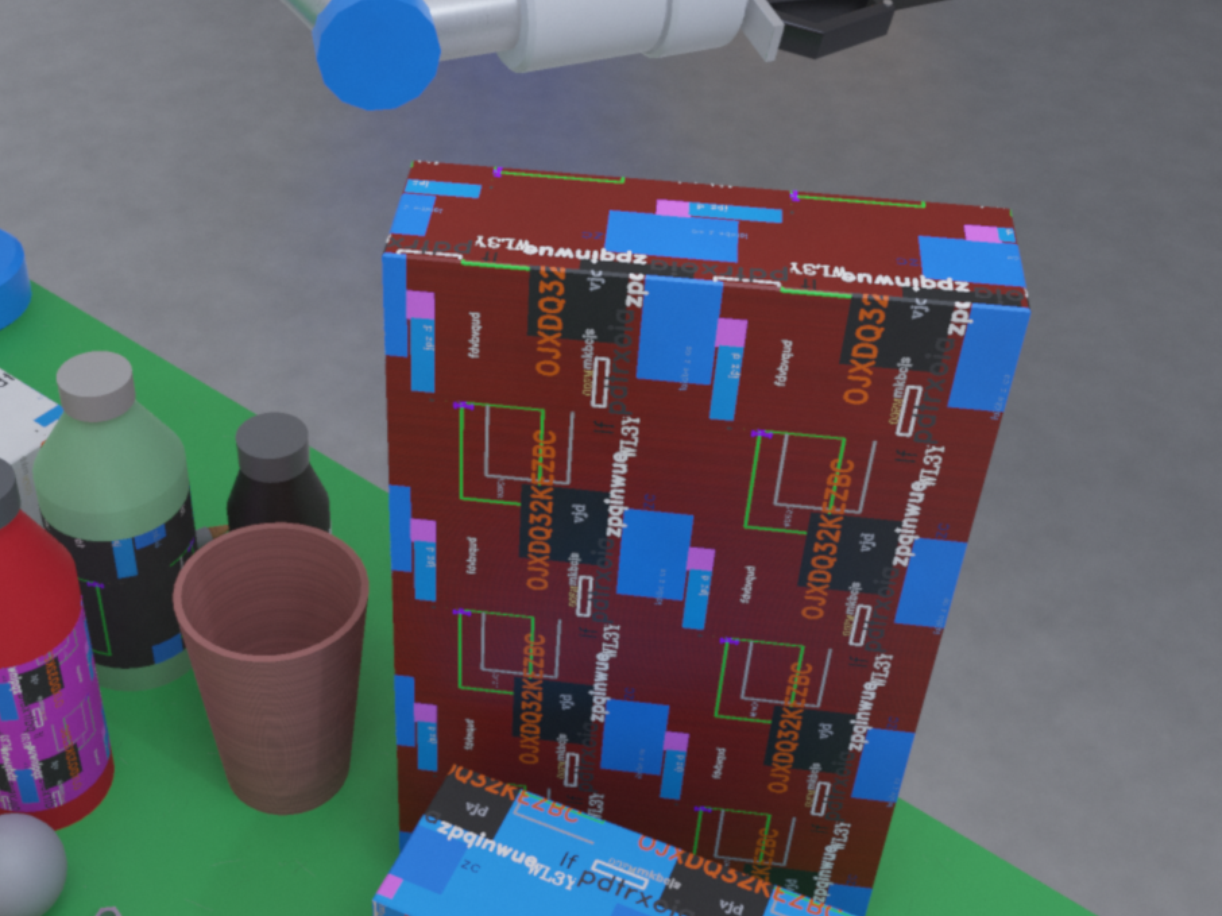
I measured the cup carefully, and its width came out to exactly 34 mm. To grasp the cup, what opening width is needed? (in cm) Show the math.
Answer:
Physical span ≈ 3.4 cm, as given
So the width is 3.4 cm.
